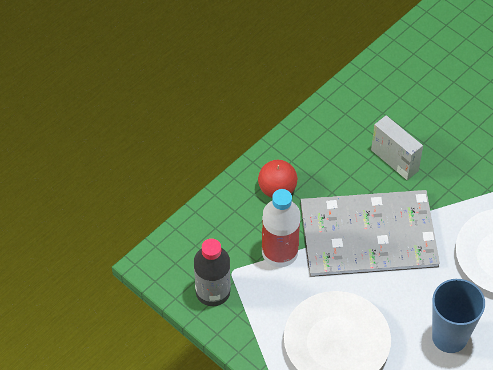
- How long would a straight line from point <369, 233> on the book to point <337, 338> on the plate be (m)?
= 0.2
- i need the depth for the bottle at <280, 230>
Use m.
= 2.22
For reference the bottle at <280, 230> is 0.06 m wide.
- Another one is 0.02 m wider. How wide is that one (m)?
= 0.08
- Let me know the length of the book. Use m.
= 0.22
